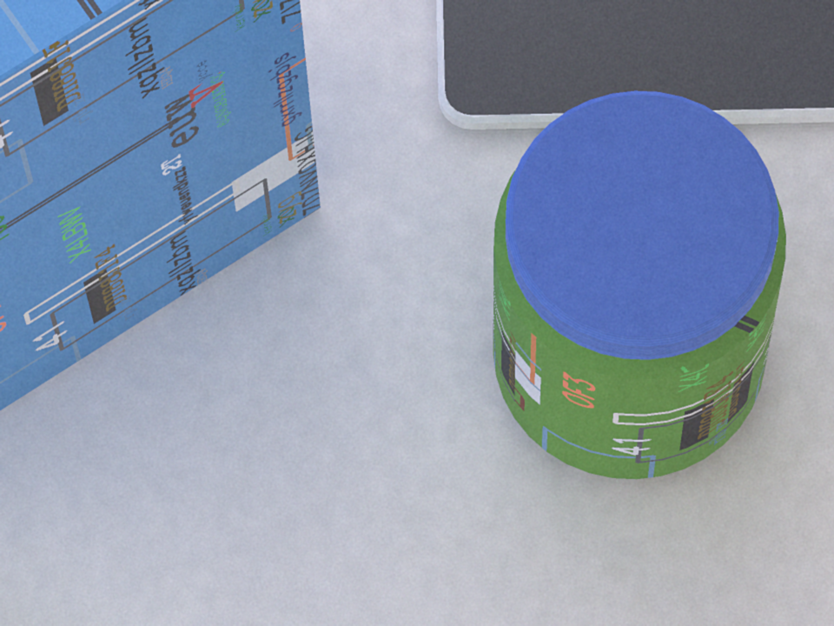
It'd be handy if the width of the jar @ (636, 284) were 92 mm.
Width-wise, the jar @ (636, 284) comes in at 79 mm.
